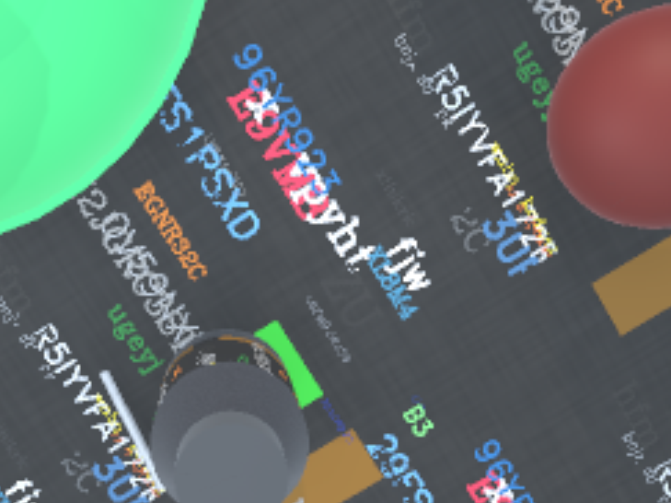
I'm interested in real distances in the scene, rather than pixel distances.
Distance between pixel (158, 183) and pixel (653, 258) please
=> roughly 177 mm
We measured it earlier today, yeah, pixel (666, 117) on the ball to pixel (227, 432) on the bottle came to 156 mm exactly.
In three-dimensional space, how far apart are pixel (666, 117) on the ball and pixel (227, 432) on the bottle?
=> 156 mm
